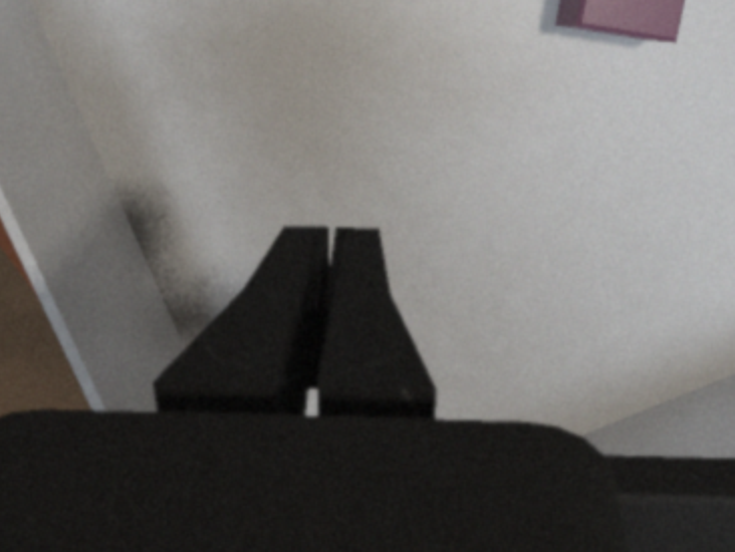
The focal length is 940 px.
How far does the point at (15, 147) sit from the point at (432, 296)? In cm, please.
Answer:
12.6
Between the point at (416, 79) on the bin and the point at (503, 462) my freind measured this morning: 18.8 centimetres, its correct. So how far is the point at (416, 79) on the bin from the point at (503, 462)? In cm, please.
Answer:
18.8
